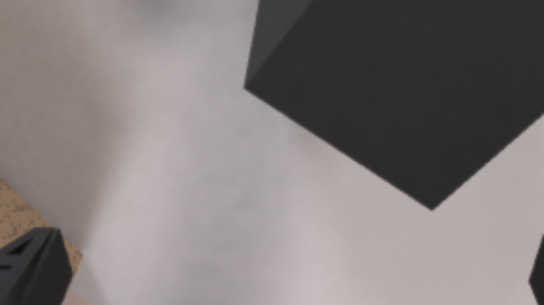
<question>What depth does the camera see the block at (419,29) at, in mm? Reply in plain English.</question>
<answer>Depth: 100 millimetres.</answer>
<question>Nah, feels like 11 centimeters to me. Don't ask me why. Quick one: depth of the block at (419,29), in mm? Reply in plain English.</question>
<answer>Depth: 100 millimetres.</answer>
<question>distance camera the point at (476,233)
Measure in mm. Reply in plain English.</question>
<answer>It's roughly 181 millimetres from the lens.</answer>
